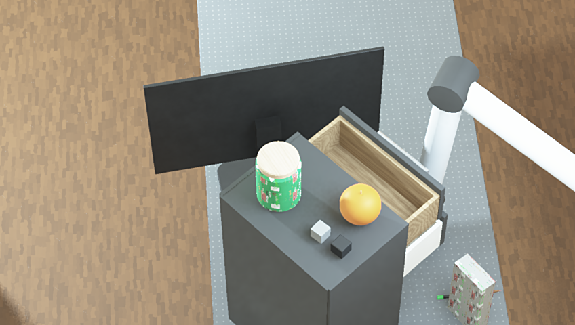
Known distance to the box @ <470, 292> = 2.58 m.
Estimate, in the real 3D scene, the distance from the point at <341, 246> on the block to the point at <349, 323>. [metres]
0.18 m
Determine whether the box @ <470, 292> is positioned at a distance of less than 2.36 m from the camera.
No
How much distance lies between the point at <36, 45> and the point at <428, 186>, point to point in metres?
1.68 m
